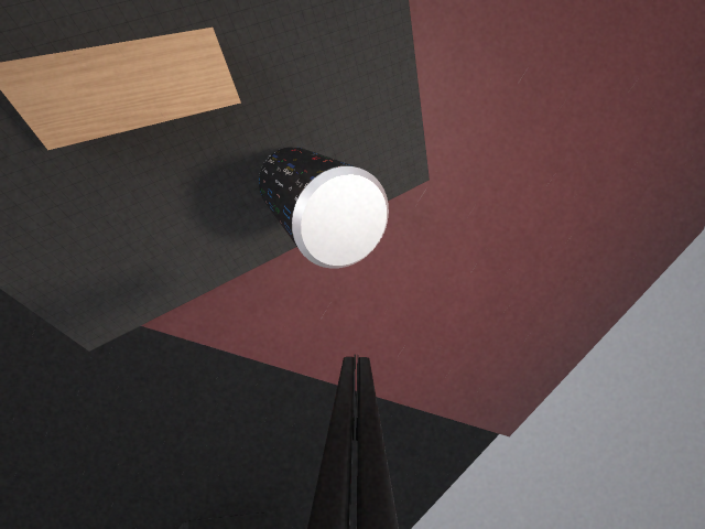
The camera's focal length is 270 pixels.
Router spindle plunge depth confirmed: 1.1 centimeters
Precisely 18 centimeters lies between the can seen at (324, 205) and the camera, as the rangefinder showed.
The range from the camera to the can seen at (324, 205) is 18 centimeters.
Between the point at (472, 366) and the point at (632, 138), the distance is 62 centimeters.
